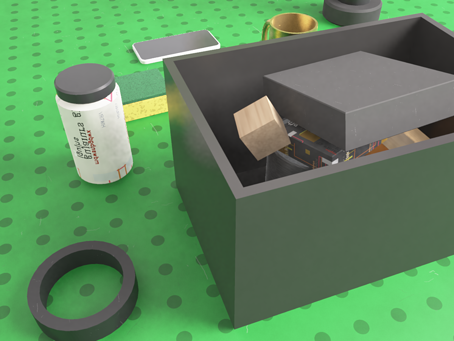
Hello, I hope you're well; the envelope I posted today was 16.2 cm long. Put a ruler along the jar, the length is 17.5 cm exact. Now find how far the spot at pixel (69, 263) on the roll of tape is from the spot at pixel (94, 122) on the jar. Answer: It comes to 18.5 cm.
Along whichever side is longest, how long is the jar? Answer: It's 17.5 cm.
